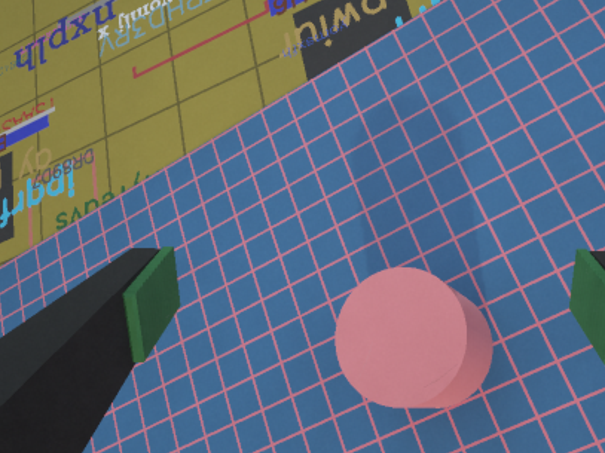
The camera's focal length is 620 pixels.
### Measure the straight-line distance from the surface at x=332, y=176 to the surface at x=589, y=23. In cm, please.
9.9 cm.

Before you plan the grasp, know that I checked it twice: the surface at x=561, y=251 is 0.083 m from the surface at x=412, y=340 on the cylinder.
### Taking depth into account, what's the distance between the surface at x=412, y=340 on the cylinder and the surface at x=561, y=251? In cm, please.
8.3 cm.

